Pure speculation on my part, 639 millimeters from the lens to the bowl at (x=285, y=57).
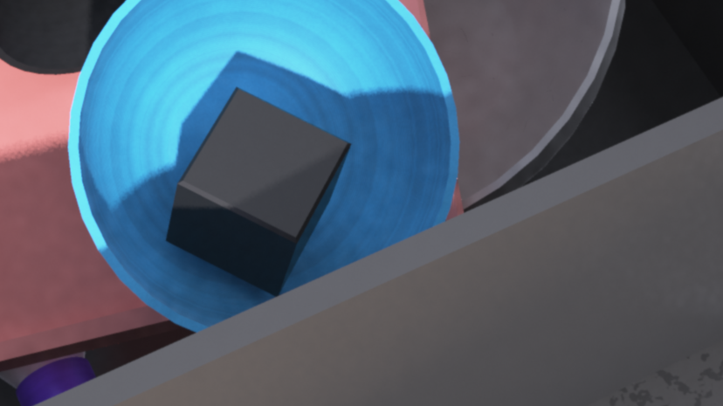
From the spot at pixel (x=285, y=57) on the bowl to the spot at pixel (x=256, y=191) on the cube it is 74 millimeters.
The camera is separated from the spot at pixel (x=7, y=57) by 570 millimeters.
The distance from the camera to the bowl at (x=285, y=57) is 548 millimeters.
